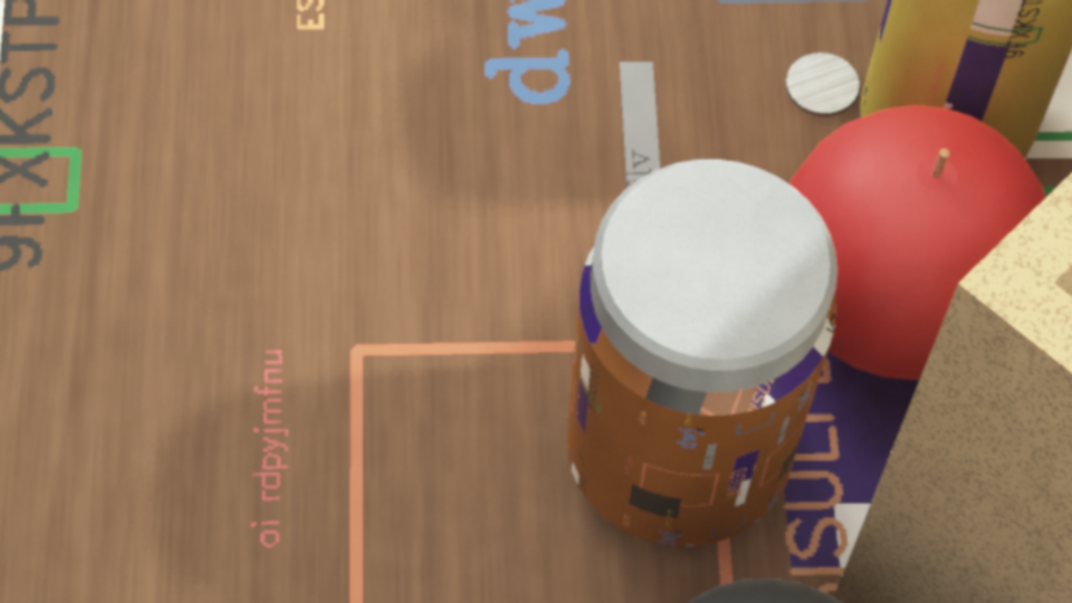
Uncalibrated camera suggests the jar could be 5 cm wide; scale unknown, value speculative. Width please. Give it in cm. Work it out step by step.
Depth ≈ 52.7 cm
Edges: (577, 315), (814, 388)
Size in the image = √((814 - 577)² + (388 - 315)²) = 248 px
Focal length ≈ 2170 px
Physical size = depth · size in the image / focal length = 52.7 · 248 / 2170 = 6.0 cm
